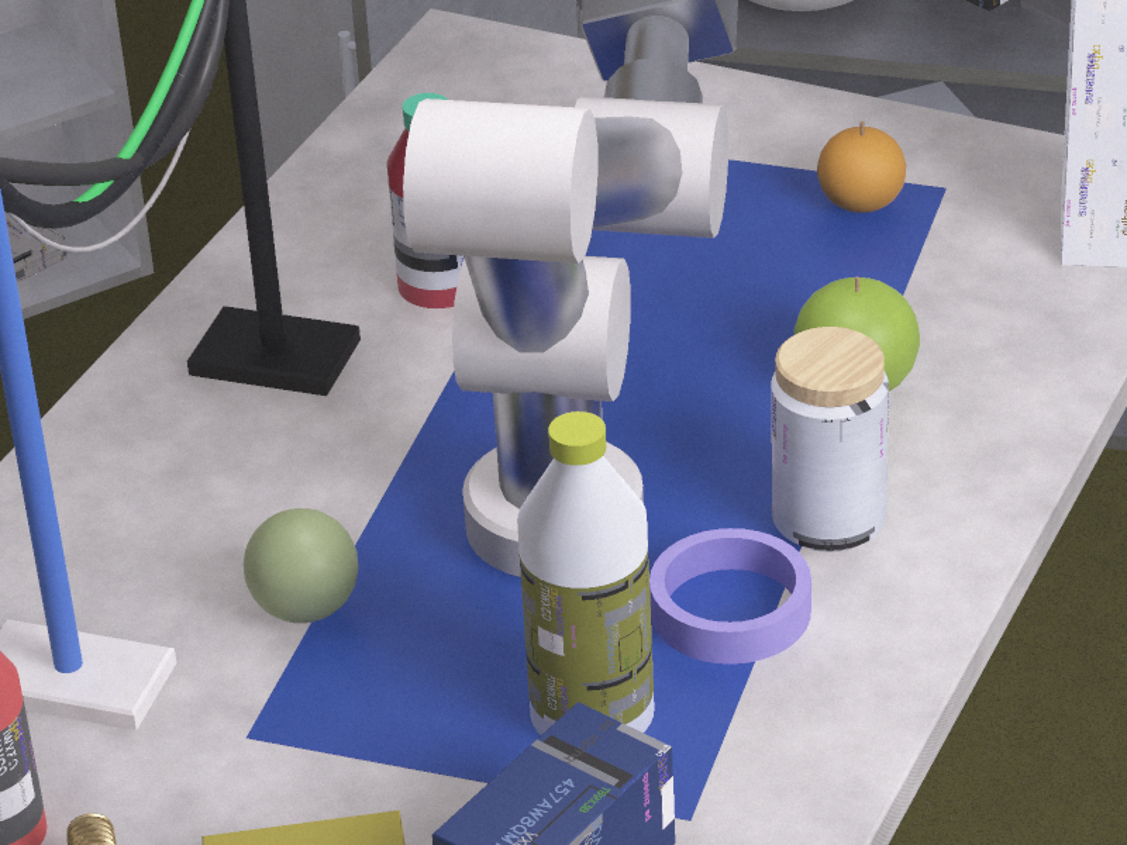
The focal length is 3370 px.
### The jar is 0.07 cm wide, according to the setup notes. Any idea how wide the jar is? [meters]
About 0.07 m, going by the photo. Is 0.07 cm a typo?

